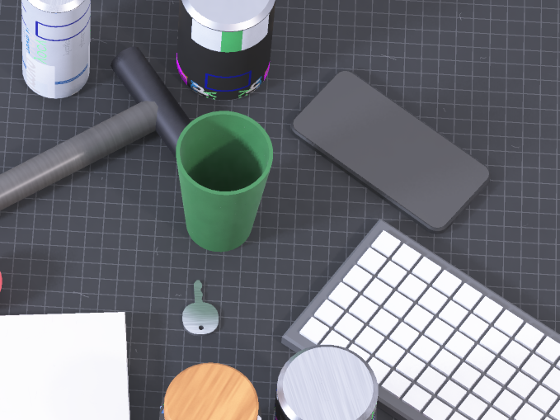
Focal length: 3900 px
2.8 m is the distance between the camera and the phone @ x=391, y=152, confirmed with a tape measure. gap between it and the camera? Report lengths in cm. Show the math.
Depth ~ 280.0 cm (given)
So the depth is 280.0 cm.
